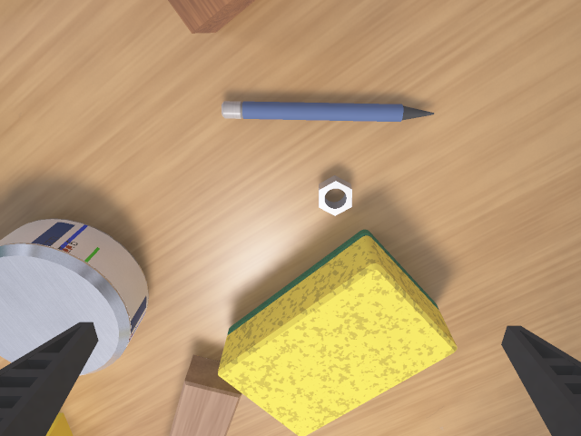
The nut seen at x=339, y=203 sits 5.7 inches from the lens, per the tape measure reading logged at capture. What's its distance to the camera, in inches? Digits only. 5.7
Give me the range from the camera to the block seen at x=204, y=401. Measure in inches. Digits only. 6.8
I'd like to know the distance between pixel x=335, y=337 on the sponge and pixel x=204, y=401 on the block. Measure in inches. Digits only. 2.9
